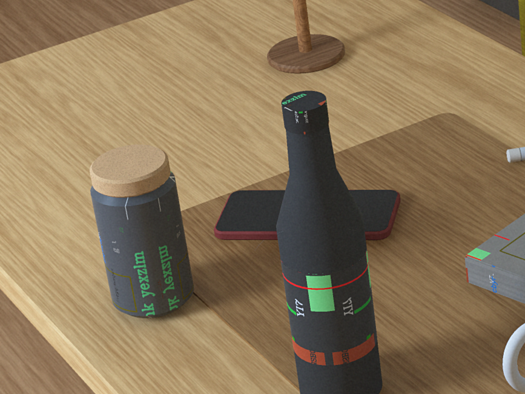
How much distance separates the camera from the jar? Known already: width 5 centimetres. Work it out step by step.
True span = 5.0 cm (from the question)
Edge pixels: (99, 239), (182, 223)
Apparent span = √((182 − 99)² + (239 − 223)²) = 85 px
Focal length ≈ 1850 px
Distance from the camera = focal length × true span / apparent span = 1850 × 5.0 / 85 = 108.8 cm
